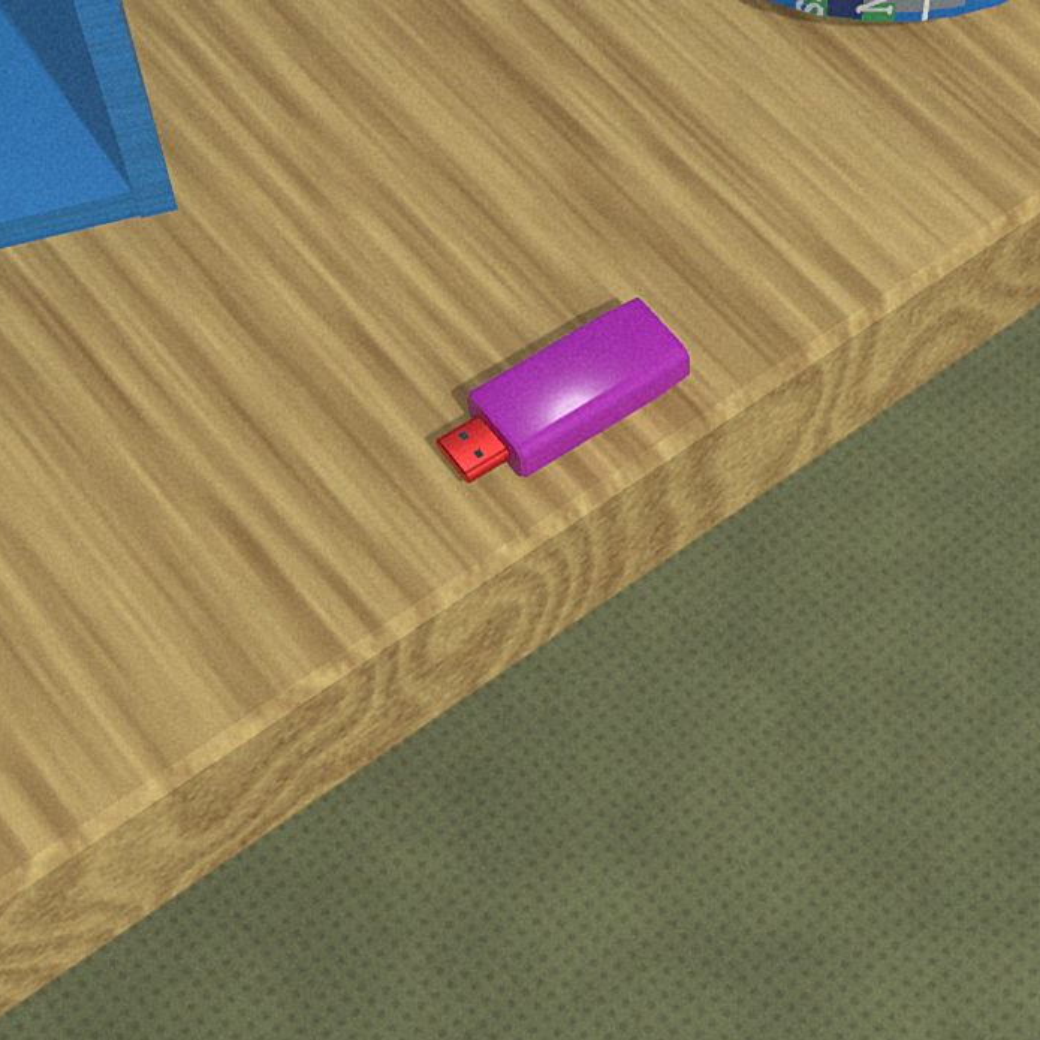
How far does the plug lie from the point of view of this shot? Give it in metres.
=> 0.305 m
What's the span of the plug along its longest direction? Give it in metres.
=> 0.036 m
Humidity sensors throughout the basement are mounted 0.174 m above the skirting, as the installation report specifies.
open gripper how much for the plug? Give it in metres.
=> 0.014 m
